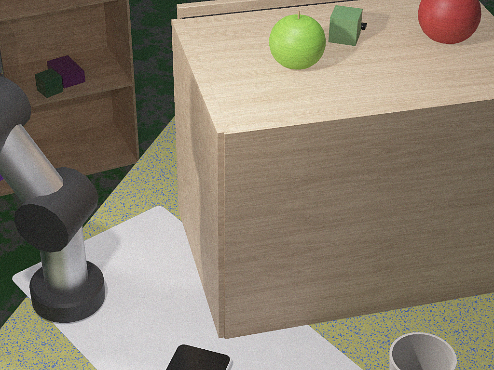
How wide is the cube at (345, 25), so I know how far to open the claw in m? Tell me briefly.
The width across the cube at (345, 25) works out to 0.04 m.

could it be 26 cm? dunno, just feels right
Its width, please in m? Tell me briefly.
The physical width of the cube at (345, 25) comes out to 0.04 m.

